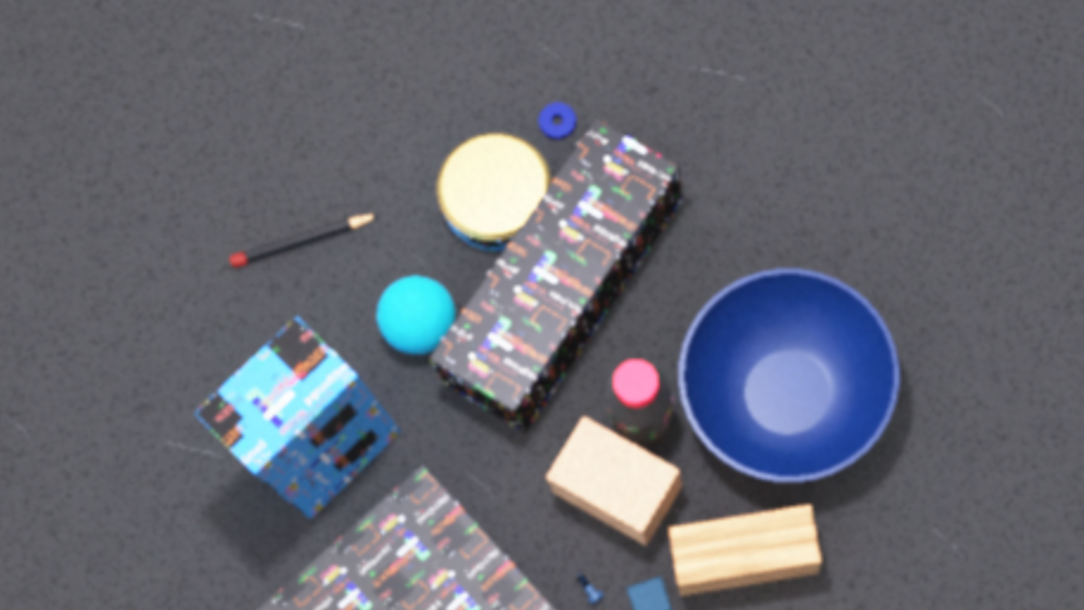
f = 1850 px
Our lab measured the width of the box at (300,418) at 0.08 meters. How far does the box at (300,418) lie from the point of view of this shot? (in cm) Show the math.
Actual span ~ 8.0 cm (your figure)
Opposite edges: (250, 469), (349, 370)
Span in the image = sqrt((349 - 250)**2 + (469 - 370)**2) = 140 px
Depth = focal length * actual span / span in the image = 1850 * 8.0 / 140 = 105.7 cm
